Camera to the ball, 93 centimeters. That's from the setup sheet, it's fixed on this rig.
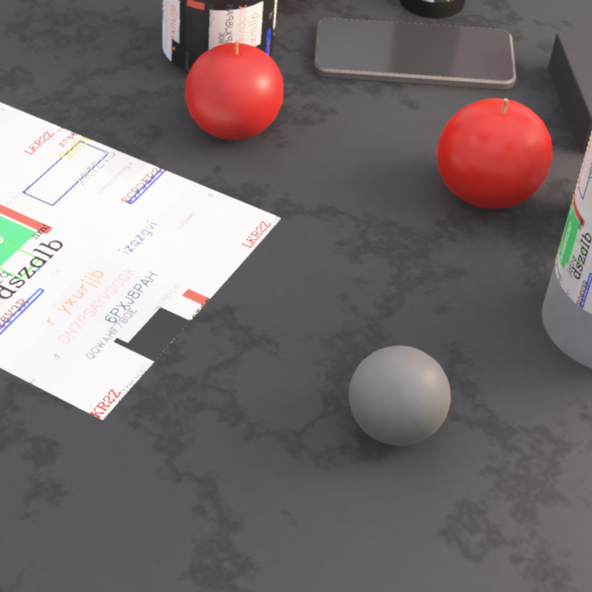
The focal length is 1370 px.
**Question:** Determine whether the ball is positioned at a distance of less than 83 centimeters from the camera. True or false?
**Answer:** false

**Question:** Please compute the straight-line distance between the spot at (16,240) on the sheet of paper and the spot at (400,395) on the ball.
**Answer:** 36.5 centimeters

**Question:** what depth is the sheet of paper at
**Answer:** 113.9 centimeters

